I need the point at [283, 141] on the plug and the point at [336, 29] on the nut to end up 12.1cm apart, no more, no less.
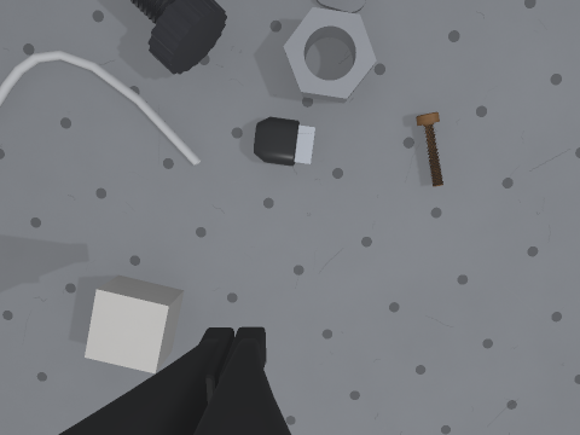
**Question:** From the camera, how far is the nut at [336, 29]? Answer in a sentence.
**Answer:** Seen from the camera, the nut at [336, 29] lies at a depth of 20.5cm.

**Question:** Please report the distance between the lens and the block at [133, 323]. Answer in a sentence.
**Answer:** The depth of the block at [133, 323] is 22.5cm.

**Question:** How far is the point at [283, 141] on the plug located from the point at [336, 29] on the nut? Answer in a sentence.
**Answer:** The point at [283, 141] on the plug and the point at [336, 29] on the nut are 5.9cm apart.

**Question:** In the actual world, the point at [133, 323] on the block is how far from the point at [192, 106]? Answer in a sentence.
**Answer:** As the crow flies, the point at [133, 323] on the block to the point at [192, 106] is 11.6cm.

